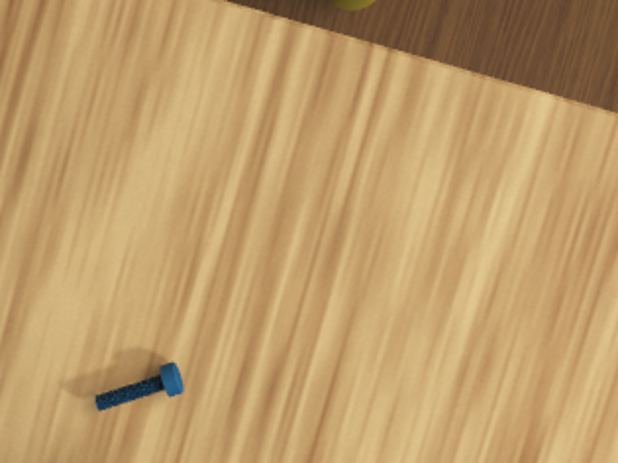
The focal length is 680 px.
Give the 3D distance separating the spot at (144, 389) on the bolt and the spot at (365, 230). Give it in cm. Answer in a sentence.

The segment joining the spot at (144, 389) on the bolt and the spot at (365, 230) has a length of 9.6 centimeters.

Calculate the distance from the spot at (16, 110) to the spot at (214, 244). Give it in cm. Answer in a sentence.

The direct distance between the spot at (16, 110) and the spot at (214, 244) works out to 8.4 centimeters.

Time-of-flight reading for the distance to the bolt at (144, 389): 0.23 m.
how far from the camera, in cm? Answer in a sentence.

Relative to the camera, the bolt at (144, 389) sits at a depth of 23 centimeters.

